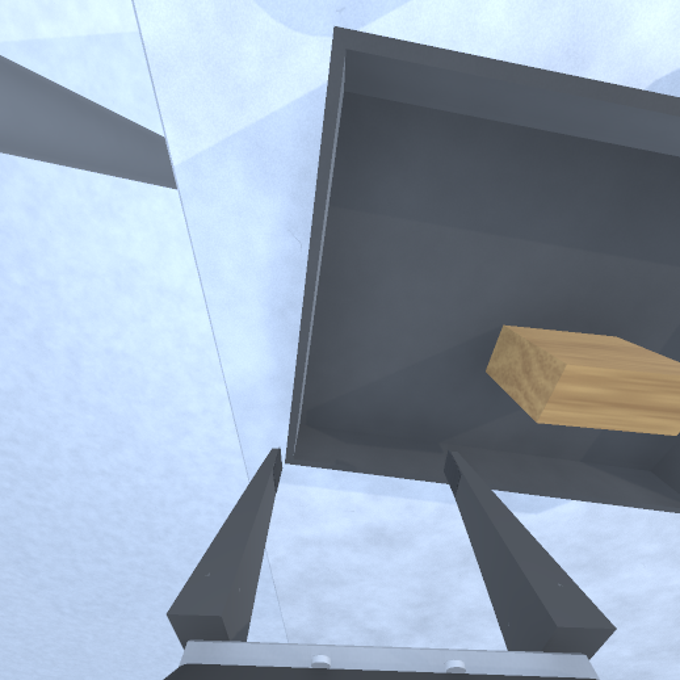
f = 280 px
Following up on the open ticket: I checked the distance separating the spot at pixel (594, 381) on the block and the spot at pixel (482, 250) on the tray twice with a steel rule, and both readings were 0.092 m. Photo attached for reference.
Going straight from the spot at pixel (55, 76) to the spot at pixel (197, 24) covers 1.203 m.
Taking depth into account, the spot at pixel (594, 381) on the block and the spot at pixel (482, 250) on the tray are 0.092 m apart.
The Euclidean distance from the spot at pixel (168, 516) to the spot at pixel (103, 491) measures 0.385 m.
